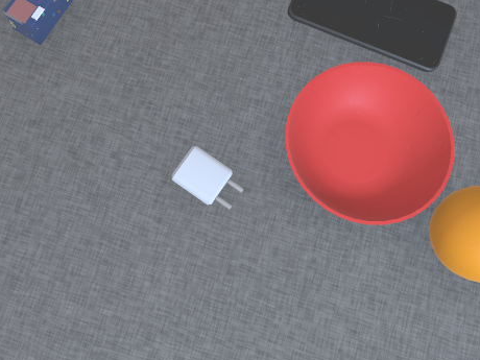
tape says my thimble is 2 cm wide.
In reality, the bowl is 14 cm wide.
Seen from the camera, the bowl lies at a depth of 54 cm.
